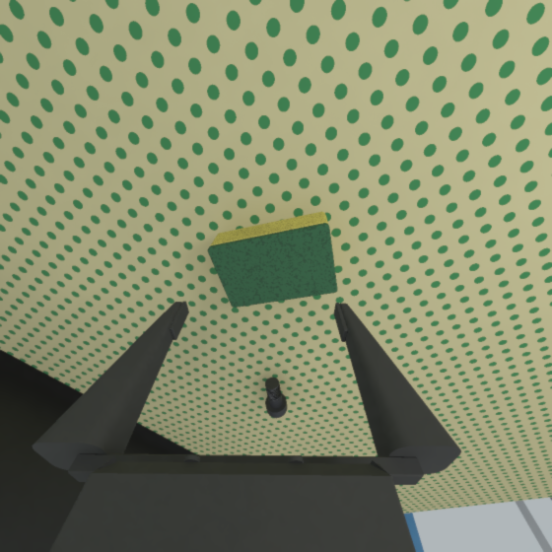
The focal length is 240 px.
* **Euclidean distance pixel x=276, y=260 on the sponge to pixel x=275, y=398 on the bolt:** 22.2 cm
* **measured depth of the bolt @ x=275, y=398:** 33.1 cm
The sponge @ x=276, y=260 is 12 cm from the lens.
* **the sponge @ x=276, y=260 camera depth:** 12 cm
